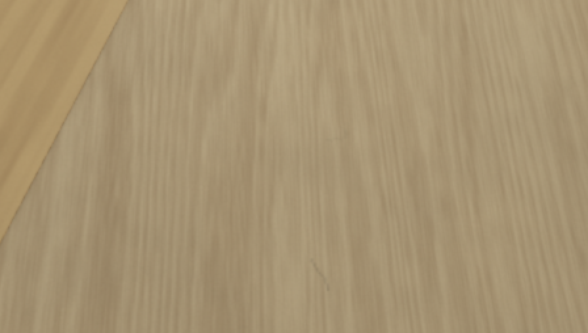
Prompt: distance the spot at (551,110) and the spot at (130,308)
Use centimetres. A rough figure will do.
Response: 15 centimeters

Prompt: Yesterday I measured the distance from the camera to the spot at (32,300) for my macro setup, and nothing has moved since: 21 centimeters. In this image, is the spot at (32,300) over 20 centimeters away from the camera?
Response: yes

